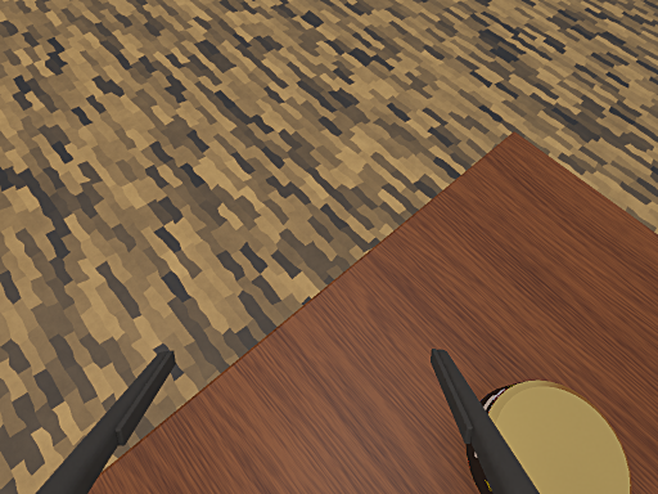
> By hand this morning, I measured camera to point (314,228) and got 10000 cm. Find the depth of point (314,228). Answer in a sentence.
I think there's been a mix-up: it looks like 105.1 cm, not 10000 cm.
